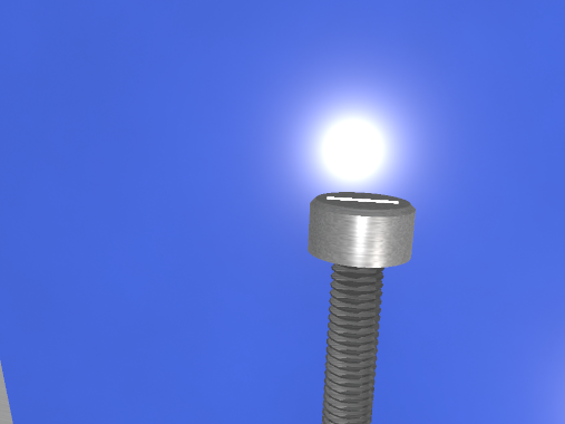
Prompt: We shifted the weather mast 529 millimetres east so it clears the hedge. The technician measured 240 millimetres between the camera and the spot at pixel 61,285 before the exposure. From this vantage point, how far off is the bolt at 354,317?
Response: 196 millimetres.

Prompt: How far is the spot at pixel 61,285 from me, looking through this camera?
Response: 240 millimetres, as you mentioned.

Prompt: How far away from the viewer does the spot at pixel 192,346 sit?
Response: That's 238 millimetres.

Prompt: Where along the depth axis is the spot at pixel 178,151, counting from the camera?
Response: It's 221 millimetres away.

